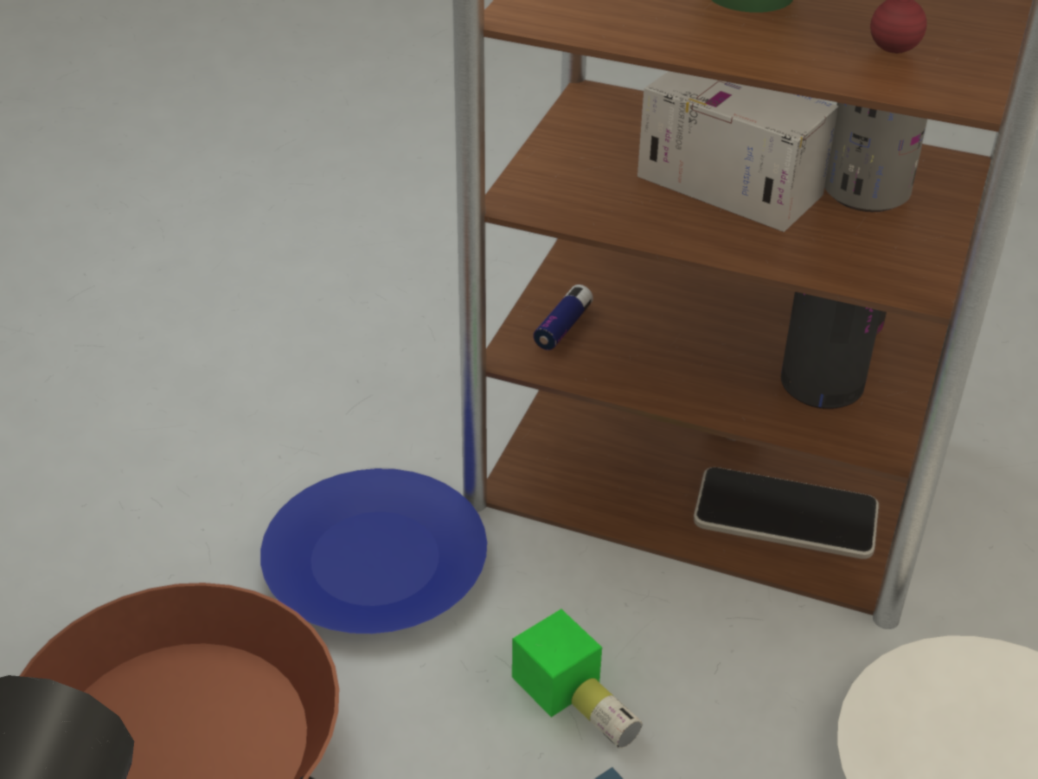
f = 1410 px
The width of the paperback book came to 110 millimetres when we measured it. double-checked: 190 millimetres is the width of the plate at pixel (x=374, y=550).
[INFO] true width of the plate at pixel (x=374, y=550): 190 millimetres.
